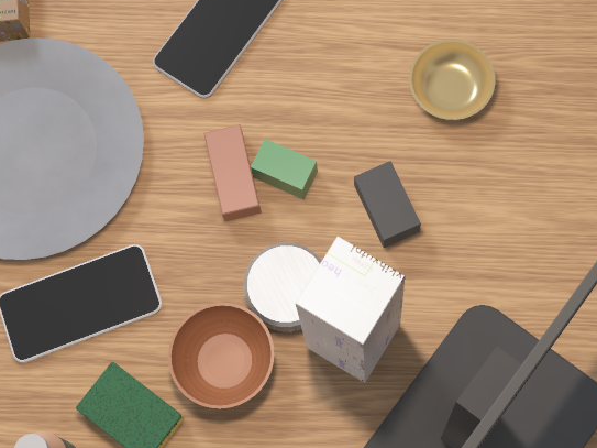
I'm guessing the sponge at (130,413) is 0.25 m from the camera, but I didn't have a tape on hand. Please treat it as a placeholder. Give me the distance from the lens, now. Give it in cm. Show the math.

True size ≈ 9.0 cm
Edges: (94, 385), (166, 441)
Apparent size = √((166 − 94)² + (441 − 385)²) = 91 px
Focal length ≈ 1380 px
Depth = focal length × true size ÷ apparent size = 1380 × 9.0 ÷ 91 = 136.5 cm
